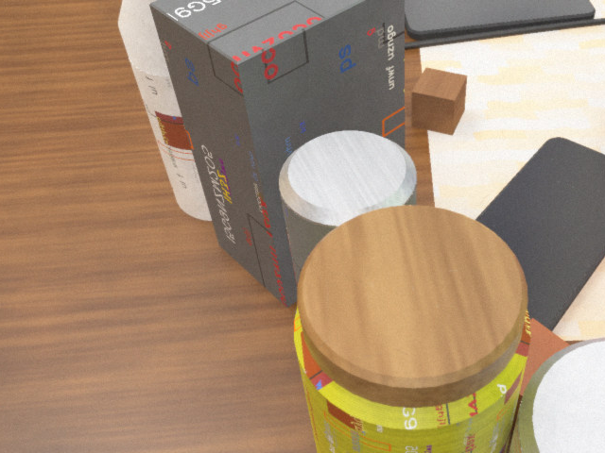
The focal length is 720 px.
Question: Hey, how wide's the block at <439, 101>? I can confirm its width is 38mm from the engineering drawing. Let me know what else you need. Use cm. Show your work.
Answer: Actual size: about 3.8 cm (your figure)
No estimate is needed, so the answer is 3.8 cm.
